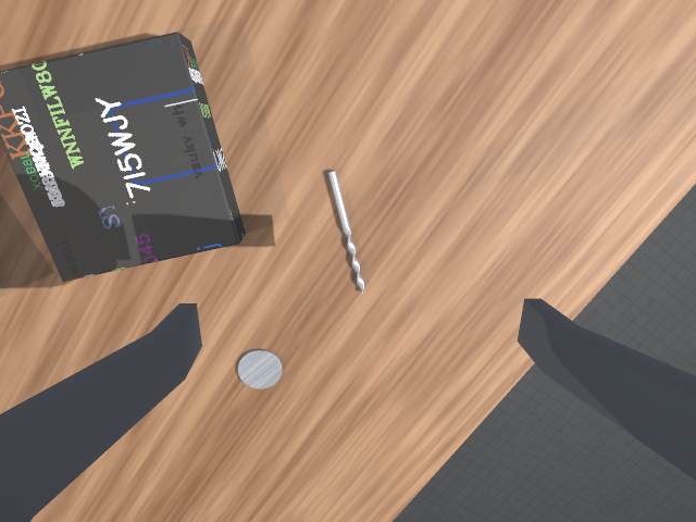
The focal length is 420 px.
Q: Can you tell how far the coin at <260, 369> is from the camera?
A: 9.2 in.
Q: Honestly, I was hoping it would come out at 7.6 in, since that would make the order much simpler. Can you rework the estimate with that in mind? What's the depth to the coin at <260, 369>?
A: 9.2 in.
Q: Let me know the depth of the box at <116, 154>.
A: 6.9 in.
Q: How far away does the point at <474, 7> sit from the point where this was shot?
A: 7.4 in.
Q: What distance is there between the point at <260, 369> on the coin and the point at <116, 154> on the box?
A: 5.1 in.
